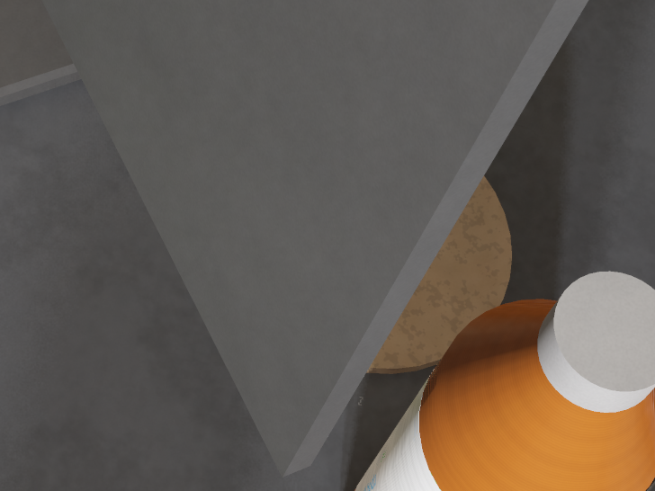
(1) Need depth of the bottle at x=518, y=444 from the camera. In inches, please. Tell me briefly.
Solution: Depth: 22.8 inches.
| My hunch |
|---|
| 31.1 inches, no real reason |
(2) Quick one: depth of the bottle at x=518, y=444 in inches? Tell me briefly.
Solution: Maybe 22.8 inches.
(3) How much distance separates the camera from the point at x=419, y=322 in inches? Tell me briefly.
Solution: 28.7 inches from the camera.
